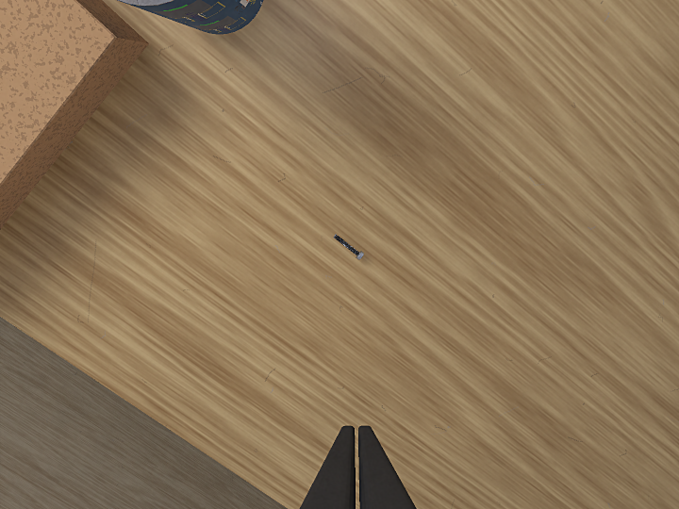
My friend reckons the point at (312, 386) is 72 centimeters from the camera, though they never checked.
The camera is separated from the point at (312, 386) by 38 centimeters.
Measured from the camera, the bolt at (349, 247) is 35 centimeters away.
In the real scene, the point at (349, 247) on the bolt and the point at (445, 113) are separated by 10 centimeters, point to point.
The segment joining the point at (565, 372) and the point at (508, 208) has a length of 12 centimeters.
